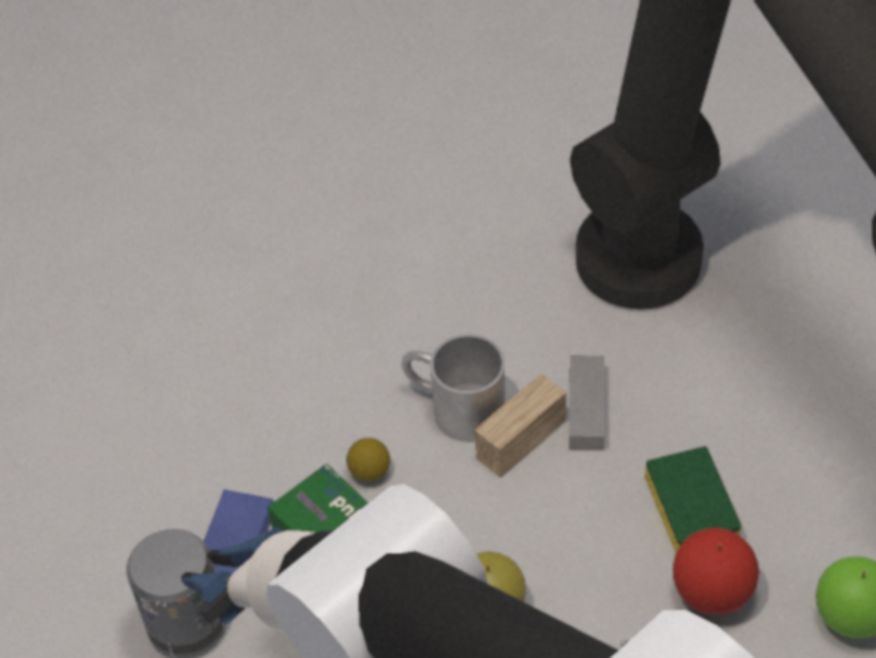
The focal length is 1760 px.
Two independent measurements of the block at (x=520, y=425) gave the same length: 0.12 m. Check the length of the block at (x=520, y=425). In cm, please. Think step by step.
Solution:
Real size = 12.0 cm (your figure)
So the length is 12.0 cm.
